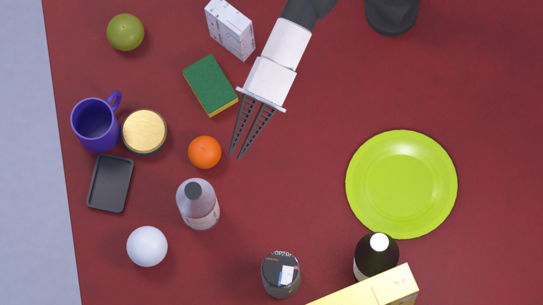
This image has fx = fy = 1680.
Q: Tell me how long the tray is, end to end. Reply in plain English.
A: I make the tray about 0.1 metres.
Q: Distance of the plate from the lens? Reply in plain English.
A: It's 3.07 metres away.
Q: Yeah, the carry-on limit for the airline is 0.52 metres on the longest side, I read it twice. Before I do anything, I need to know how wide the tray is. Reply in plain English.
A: I'd put it at 0.07 metres.
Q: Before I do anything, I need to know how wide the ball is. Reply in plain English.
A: That'd be about 0.07 metres.
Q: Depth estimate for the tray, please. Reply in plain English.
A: Close to 3.09 metres.
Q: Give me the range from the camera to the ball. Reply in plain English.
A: Close to 2.99 metres.
